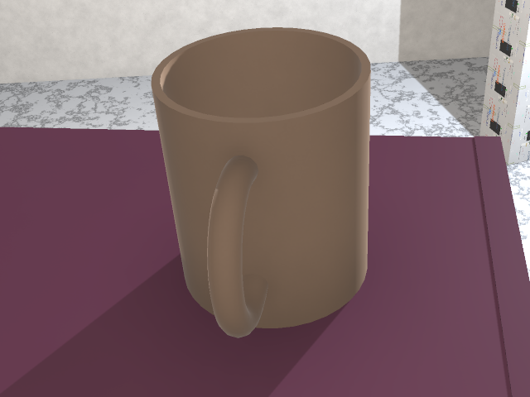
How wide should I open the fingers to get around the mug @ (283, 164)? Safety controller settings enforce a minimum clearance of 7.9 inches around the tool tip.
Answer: 2.7 inches
